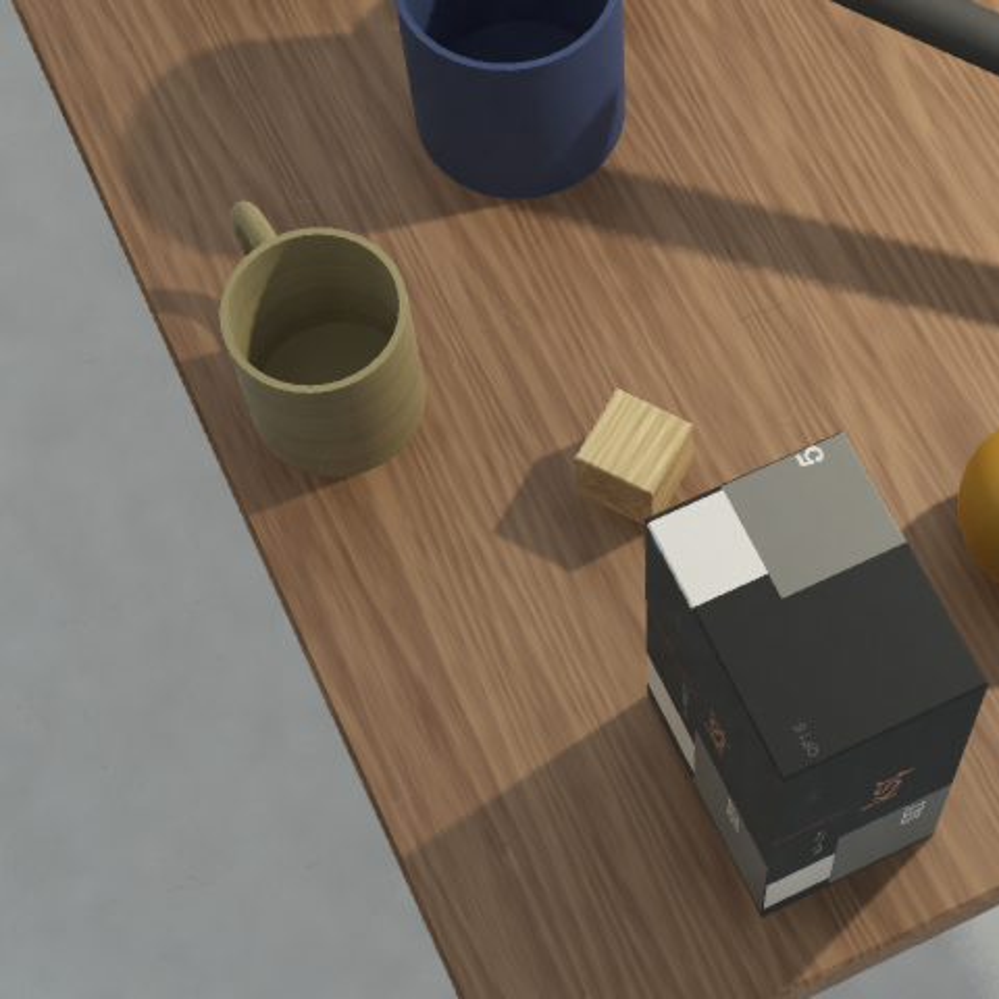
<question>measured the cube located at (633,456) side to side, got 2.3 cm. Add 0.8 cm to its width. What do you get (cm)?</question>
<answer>3.1 cm</answer>
